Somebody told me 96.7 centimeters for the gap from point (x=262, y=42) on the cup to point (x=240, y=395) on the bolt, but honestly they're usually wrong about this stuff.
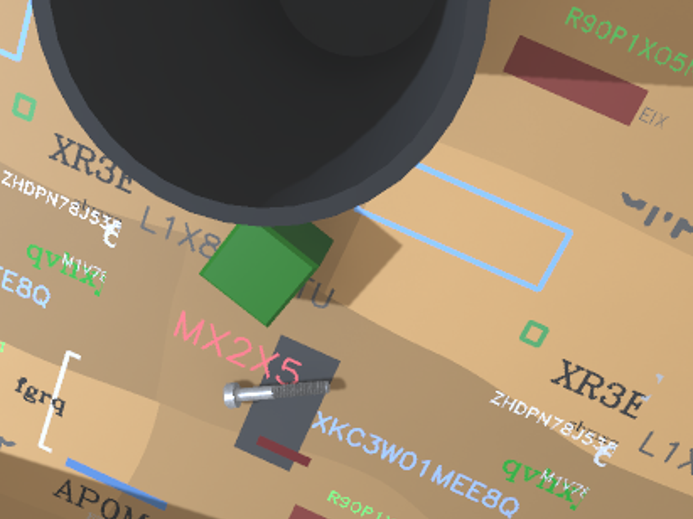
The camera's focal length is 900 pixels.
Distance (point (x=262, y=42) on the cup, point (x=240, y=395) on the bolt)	10.7 centimeters
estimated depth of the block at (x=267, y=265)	22.9 centimeters
